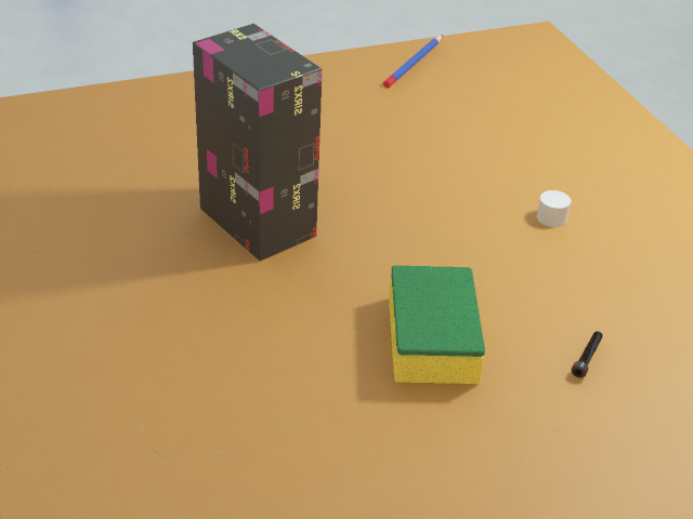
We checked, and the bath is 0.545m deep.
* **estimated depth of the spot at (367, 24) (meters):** 2.775
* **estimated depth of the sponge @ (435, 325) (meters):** 0.846
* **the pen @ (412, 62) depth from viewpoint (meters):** 1.232
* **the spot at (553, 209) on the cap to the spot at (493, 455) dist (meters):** 0.292
